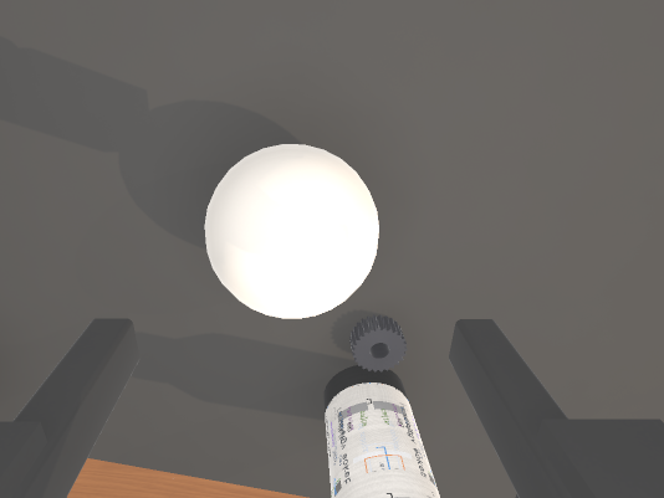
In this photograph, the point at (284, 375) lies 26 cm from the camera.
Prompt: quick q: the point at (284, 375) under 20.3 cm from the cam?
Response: No

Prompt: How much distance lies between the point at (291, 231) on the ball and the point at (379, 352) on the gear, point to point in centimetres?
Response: Roughly 12.9 cm

